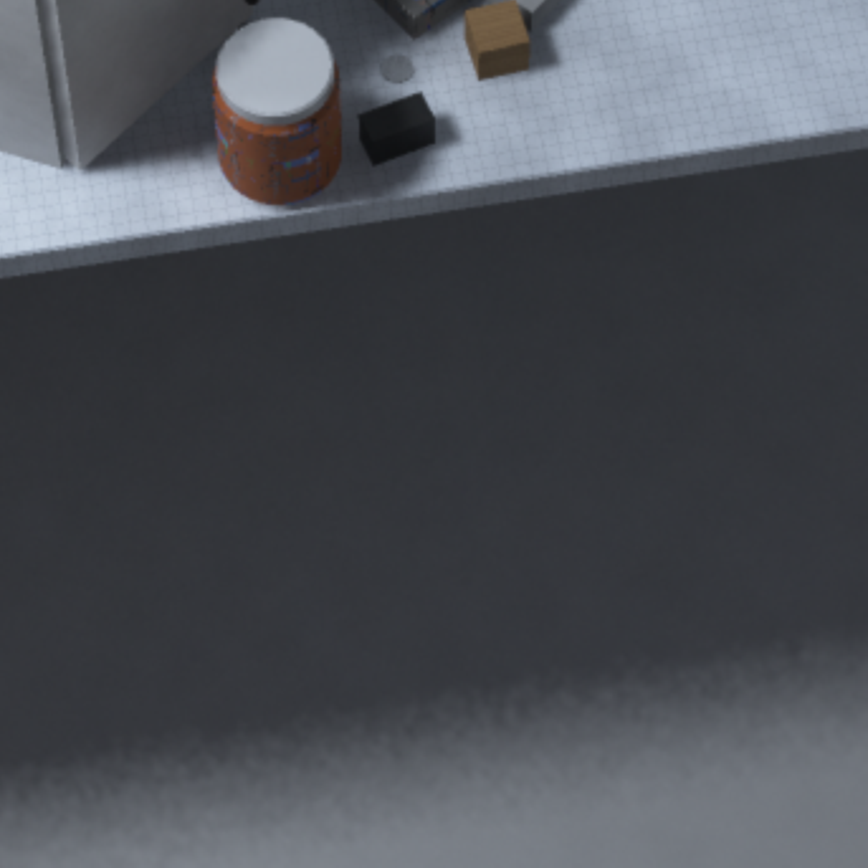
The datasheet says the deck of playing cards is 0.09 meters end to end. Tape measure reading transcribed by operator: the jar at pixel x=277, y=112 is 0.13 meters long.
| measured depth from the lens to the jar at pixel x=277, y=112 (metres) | 2.43 |
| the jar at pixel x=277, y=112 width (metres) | 0.08 |
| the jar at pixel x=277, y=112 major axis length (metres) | 0.13 |
